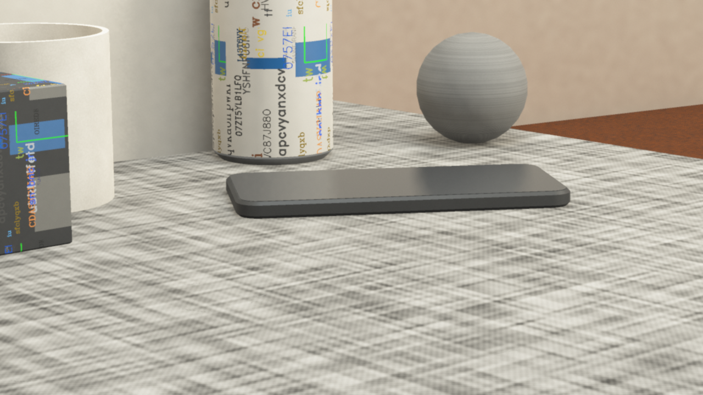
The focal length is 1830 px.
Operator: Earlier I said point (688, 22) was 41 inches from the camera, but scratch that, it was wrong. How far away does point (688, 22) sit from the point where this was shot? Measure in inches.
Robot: 214.9
